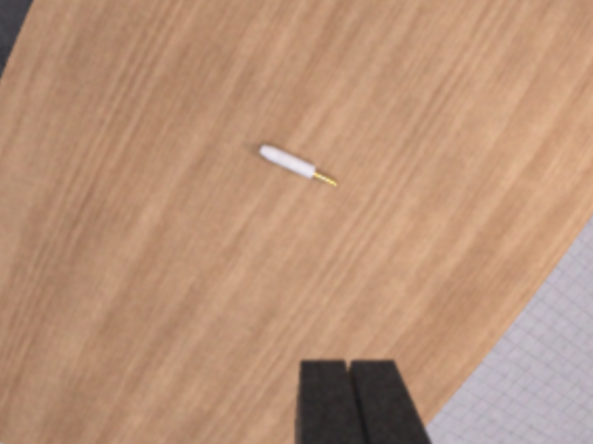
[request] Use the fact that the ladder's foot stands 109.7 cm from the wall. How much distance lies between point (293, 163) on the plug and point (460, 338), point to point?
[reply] Roughly 19.9 cm.
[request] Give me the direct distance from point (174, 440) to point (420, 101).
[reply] That's roughly 33.9 cm.
